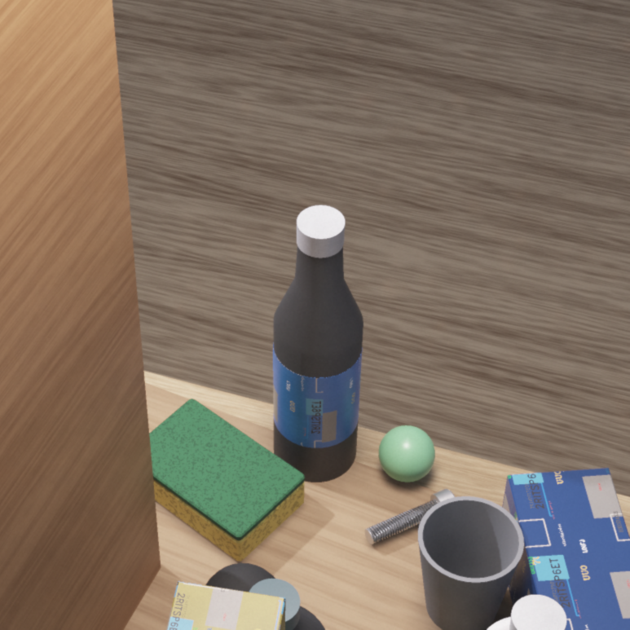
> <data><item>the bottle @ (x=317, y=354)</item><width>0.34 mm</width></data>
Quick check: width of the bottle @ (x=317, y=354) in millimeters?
It looks closer to 59 mm, so I'd double-check that 0.34 mm.
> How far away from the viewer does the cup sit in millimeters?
Approximately 1122 mm
